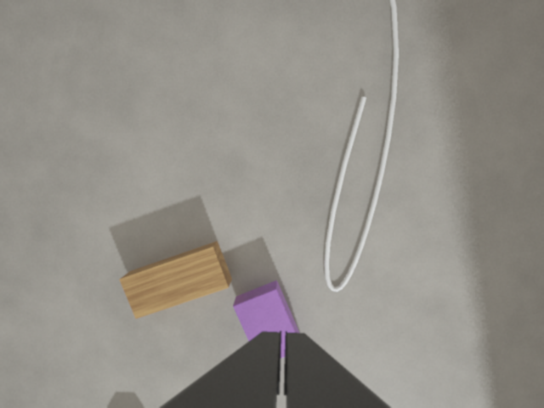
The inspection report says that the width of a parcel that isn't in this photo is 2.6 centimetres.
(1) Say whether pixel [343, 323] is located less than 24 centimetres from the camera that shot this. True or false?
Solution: False
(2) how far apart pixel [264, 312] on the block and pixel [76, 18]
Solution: Roughly 24.2 centimetres
